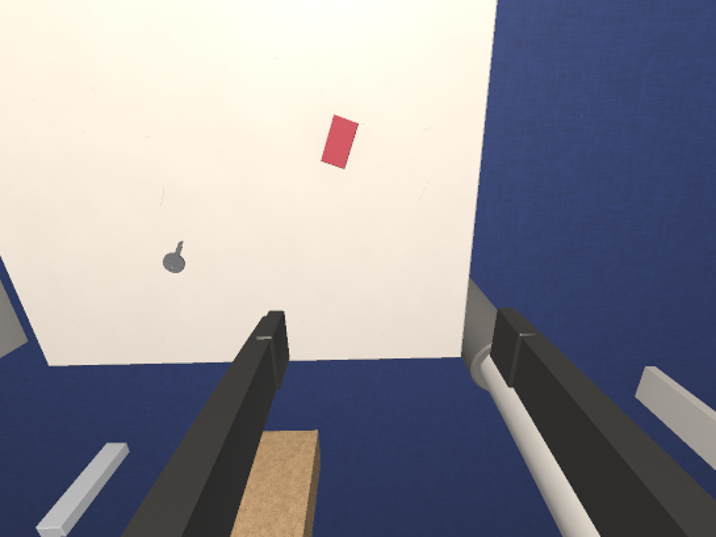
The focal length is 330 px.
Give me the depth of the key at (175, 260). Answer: 16.7 in
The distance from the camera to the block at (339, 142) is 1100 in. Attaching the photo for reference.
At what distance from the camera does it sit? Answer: It looks closer to 14.3 in, so I'd double-check that 1100 in.
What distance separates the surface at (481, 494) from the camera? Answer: 62.4 in
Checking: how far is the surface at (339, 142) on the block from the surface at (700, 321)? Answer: 64 in
